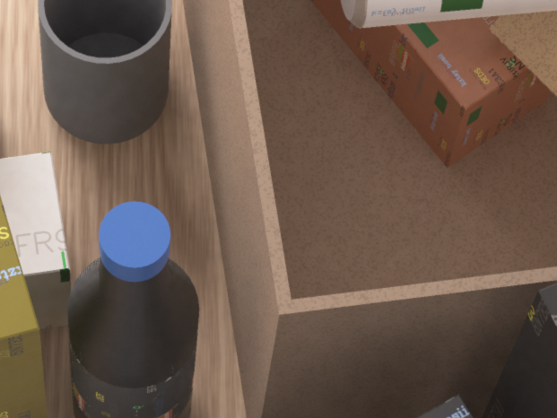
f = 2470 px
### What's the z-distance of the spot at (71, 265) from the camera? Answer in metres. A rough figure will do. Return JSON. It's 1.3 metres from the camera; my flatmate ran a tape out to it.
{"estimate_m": 1.3}

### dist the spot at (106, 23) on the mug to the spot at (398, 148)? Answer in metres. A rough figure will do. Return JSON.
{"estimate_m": 0.17}

